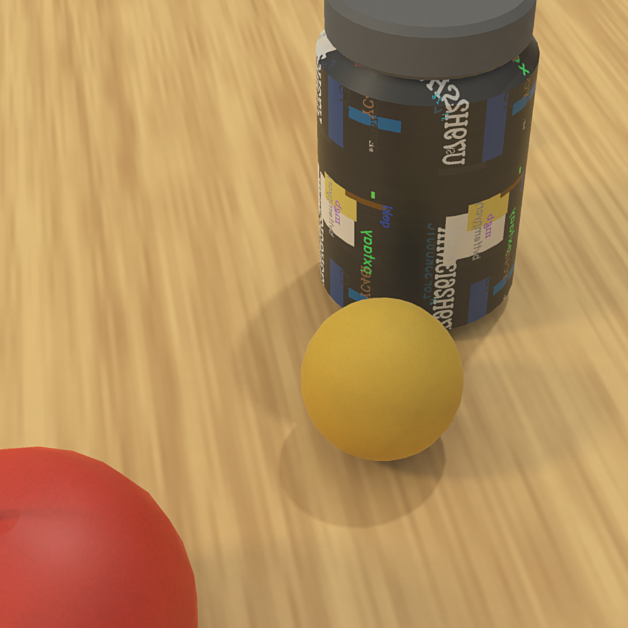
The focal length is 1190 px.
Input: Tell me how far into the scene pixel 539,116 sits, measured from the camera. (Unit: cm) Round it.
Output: 46
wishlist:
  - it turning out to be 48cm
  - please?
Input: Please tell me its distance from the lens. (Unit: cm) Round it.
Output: 46
